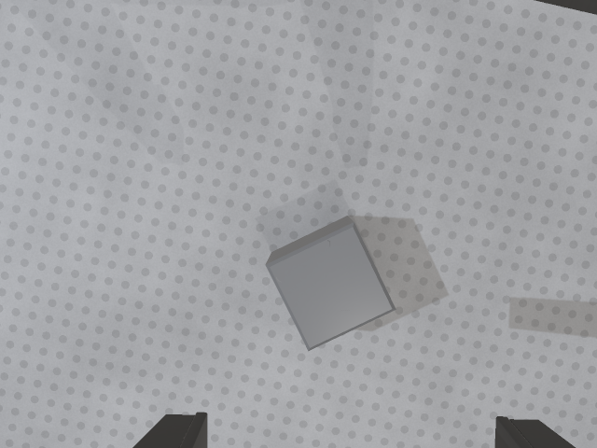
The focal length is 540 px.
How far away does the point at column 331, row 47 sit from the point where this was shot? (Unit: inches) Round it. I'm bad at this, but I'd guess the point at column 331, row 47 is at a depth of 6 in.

10

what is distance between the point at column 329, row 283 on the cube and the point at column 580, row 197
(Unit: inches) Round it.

5

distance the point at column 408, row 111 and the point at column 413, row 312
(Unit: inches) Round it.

4

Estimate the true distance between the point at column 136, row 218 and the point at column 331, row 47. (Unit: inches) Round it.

5

